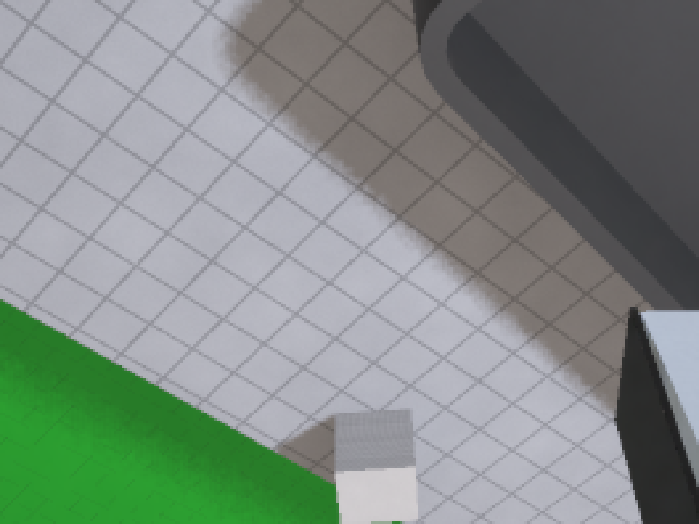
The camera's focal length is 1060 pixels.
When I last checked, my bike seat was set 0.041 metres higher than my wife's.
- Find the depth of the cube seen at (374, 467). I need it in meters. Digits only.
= 0.37
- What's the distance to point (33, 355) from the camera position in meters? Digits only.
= 1.559
